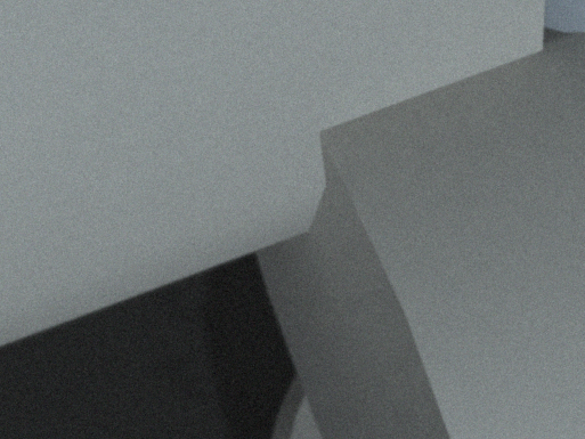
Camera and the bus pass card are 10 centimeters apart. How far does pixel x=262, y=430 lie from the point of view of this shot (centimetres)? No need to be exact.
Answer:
35 centimeters
